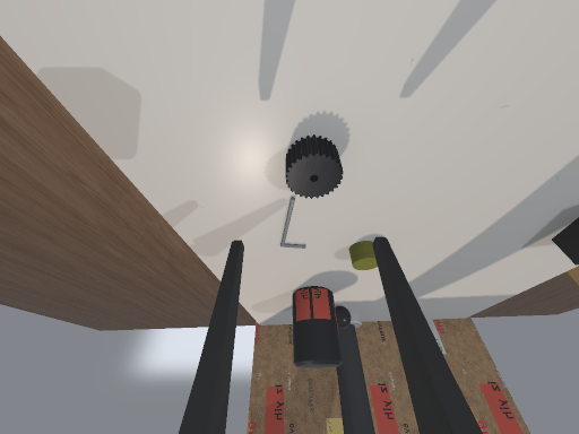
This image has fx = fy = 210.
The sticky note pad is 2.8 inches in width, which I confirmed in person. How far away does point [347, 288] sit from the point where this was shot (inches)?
Approximately 14.6 inches.
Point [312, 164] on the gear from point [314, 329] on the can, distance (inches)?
Approximately 10.6 inches.
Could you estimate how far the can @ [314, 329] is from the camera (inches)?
Approximately 12.4 inches.
